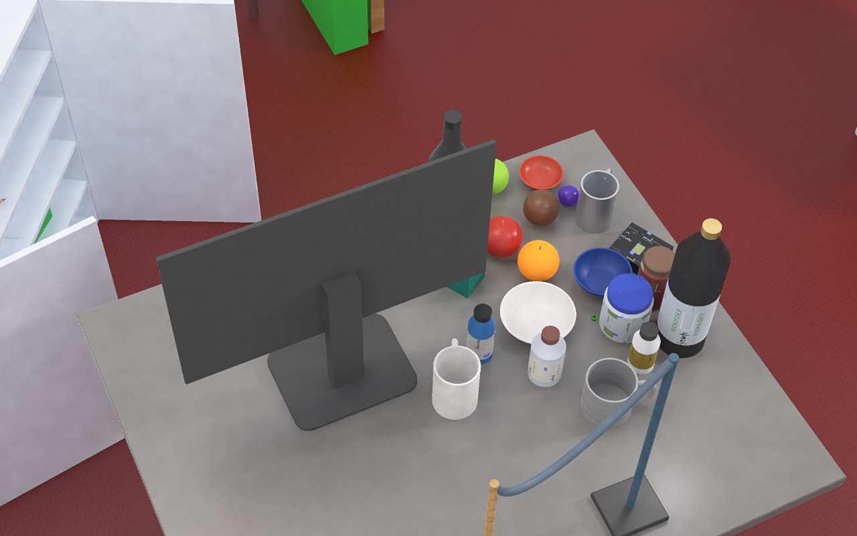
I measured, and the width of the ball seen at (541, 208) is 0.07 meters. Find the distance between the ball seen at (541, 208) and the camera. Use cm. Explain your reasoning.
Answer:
Real span ≈ 7.0 cm (given)
Endpoints: (523, 207), (559, 207)
Apparent span = 559 − 523 = 36 px
Focal length ≈ 1400 px
Depth = focal length × real span / apparent span = 1400 × 7.0 / 36 = 272.2 cm
